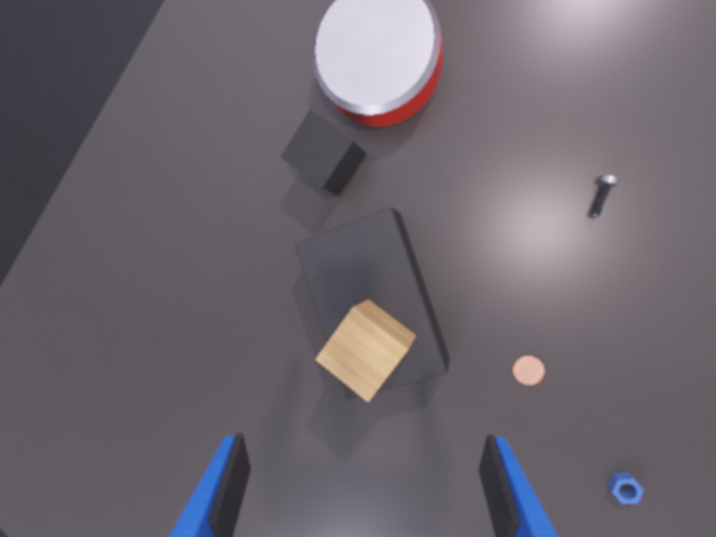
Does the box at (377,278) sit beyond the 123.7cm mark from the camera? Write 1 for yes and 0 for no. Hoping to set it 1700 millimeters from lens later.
0
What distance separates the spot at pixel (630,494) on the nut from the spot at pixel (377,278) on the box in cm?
Approximately 21.9cm.
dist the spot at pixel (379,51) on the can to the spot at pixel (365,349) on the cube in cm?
Approximately 18.6cm.
